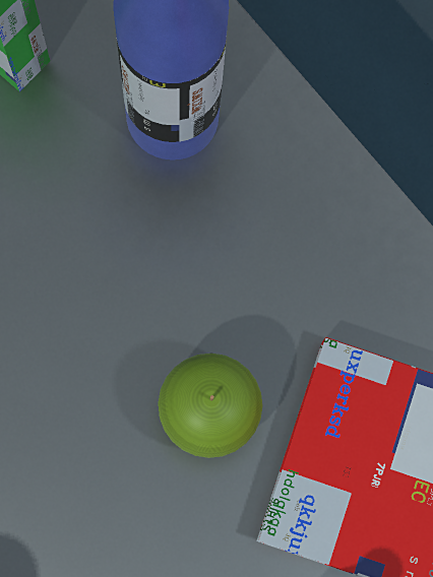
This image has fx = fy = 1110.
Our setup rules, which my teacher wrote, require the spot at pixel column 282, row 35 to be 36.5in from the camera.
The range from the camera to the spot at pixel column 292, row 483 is 32.8in.
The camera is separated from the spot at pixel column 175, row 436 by 31.9in.
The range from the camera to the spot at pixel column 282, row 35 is 58in.
